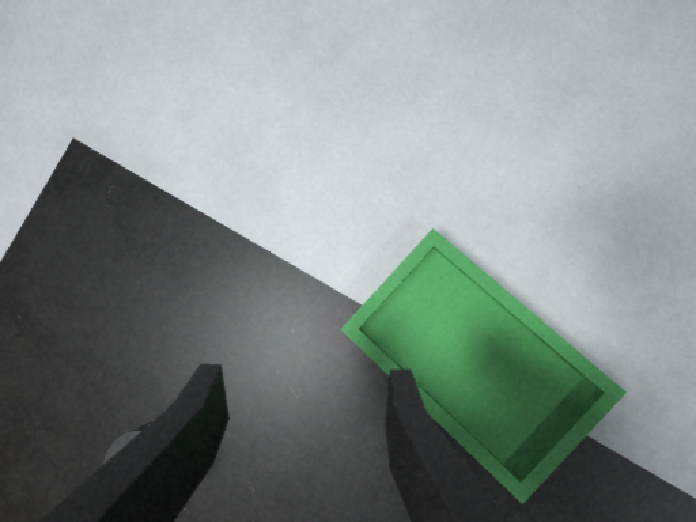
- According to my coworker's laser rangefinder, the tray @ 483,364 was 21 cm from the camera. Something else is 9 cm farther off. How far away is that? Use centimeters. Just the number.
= 30
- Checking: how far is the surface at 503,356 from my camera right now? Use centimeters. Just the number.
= 21
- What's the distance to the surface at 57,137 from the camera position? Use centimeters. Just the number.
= 27
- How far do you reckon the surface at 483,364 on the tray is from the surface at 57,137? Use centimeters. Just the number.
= 31
